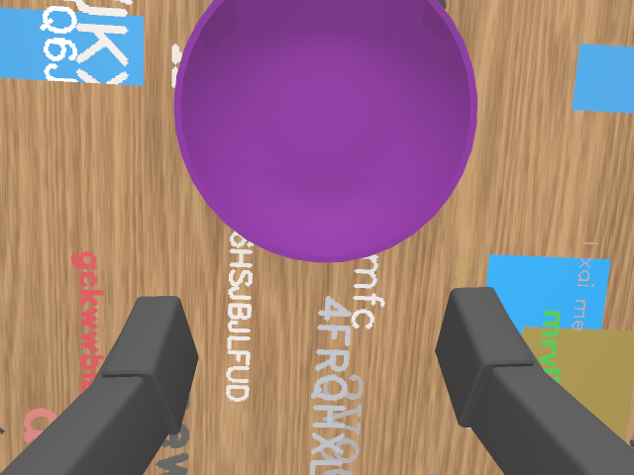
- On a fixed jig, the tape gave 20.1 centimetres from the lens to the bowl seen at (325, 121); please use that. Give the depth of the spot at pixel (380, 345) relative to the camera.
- The depth at the spot at pixel (380, 345) is 22 centimetres.
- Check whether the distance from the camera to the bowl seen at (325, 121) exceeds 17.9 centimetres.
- Yes
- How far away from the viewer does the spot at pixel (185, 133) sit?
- Relative to the camera, the spot at pixel (185, 133) sits at a depth of 17.7 centimetres.
